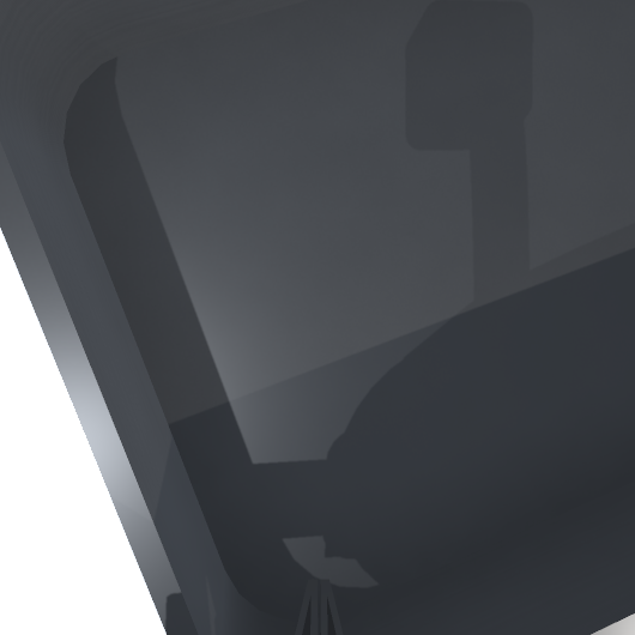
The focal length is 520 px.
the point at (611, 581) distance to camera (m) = 0.146
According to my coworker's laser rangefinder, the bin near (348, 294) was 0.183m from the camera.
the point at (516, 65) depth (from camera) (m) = 0.188
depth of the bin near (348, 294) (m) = 0.183
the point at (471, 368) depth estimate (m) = 0.191
